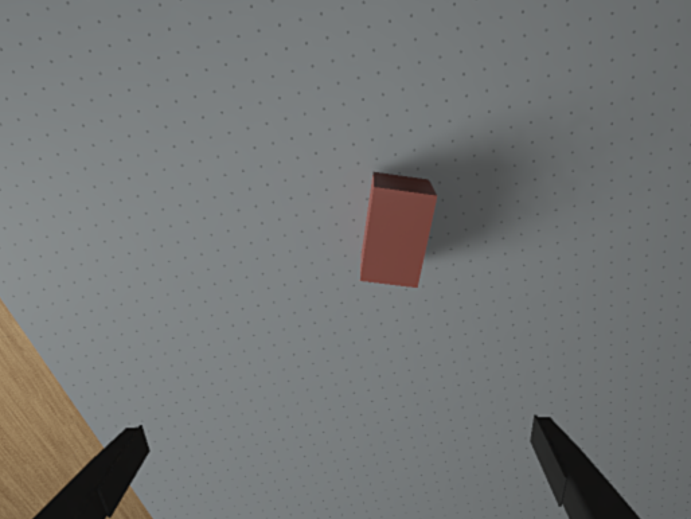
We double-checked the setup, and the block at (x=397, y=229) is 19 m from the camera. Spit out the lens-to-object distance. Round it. It looks closer to 19 cm, so I'd double-check that 19 m.
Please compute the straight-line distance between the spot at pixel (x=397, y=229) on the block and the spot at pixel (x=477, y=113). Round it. ~7 cm
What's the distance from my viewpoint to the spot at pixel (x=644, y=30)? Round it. ~17 cm
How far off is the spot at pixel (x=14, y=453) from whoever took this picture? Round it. ~142 cm
